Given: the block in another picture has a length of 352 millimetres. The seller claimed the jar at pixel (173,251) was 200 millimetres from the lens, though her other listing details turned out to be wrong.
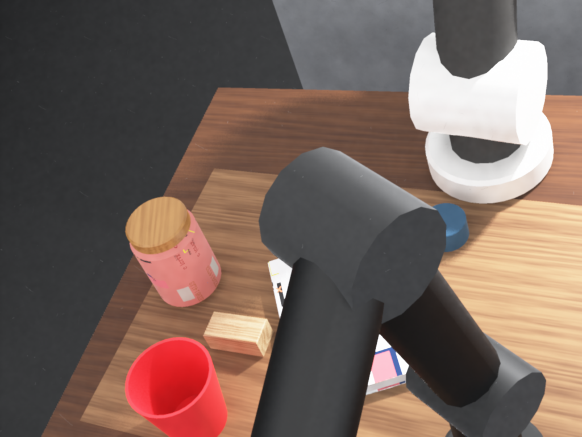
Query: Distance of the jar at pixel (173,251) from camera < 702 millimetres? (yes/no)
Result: no
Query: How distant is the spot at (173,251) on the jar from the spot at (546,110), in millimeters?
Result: 443
